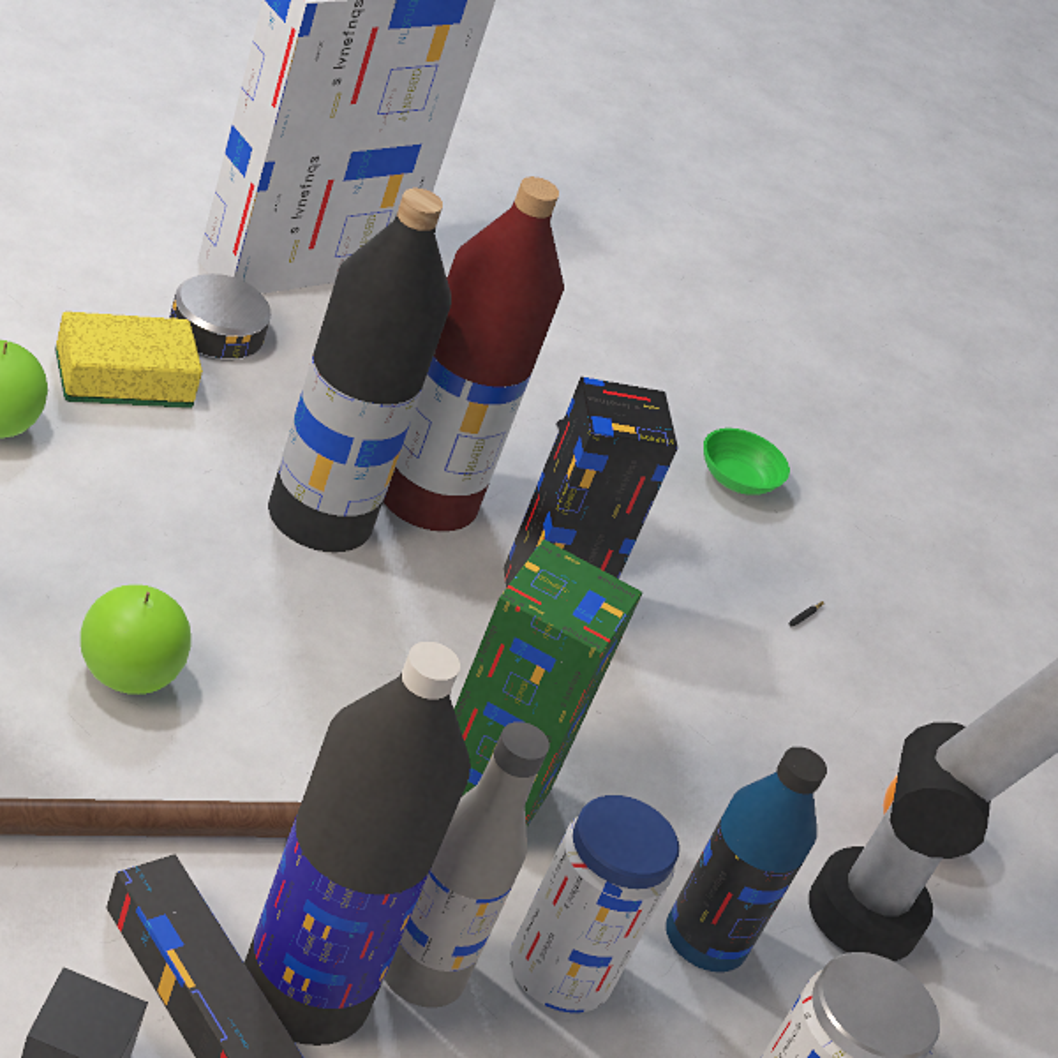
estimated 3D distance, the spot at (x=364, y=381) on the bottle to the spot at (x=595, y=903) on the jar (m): 0.45
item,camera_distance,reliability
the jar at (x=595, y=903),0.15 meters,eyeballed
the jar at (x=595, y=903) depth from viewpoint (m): 1.43
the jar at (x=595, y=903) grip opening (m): 0.07
